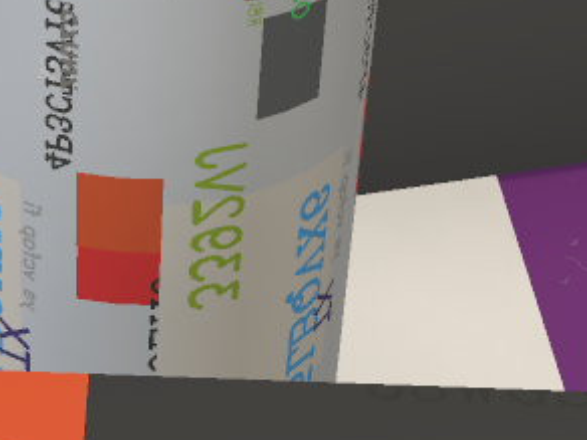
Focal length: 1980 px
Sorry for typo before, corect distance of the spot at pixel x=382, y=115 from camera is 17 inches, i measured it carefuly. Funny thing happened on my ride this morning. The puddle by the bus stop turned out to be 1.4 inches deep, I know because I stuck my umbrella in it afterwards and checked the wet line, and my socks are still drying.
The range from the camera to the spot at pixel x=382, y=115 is 17 inches.
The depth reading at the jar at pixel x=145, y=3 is 11 inches.
